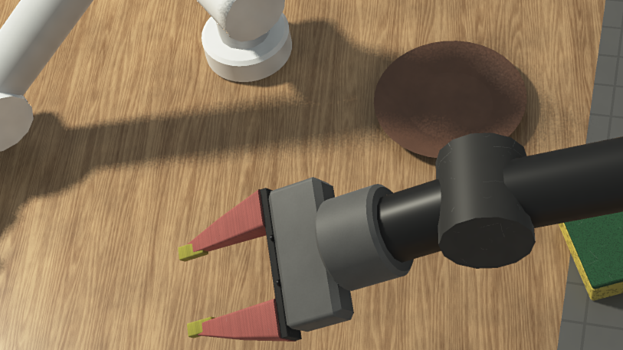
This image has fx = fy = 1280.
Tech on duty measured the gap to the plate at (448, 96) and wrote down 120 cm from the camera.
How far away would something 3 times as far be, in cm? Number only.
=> 360
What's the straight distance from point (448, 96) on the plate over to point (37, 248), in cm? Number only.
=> 40.5
